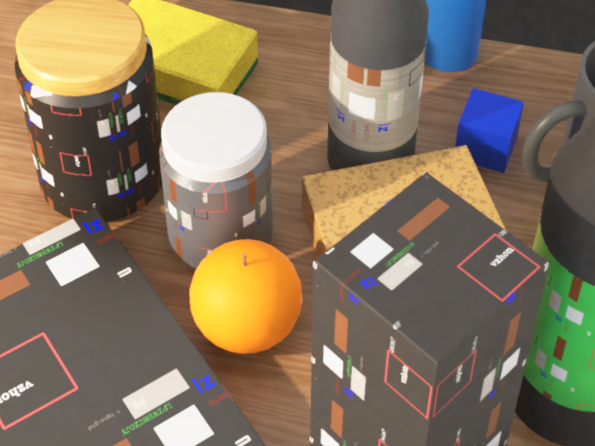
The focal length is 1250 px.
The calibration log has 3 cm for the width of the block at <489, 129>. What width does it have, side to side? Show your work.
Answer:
True size = 3.0 cm, as given
So the width is 3.0 cm.
